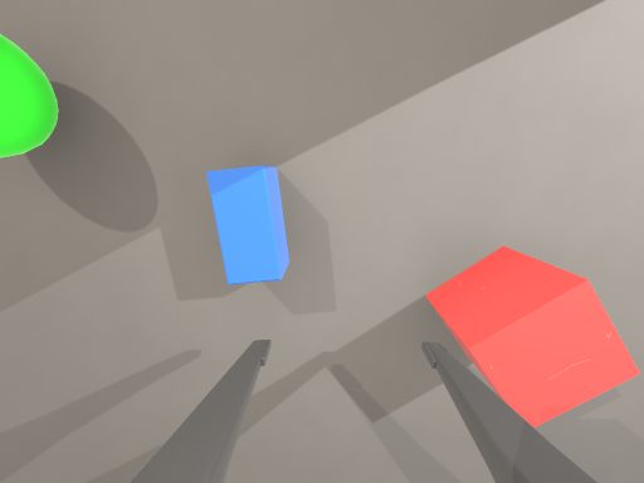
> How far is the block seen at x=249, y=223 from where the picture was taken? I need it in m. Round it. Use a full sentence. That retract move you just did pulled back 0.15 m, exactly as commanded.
The camera sees the block seen at x=249, y=223 at a depth of 0.13 m.
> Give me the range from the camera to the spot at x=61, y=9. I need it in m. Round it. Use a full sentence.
Measured from the camera, the spot at x=61, y=9 is 0.14 m away.
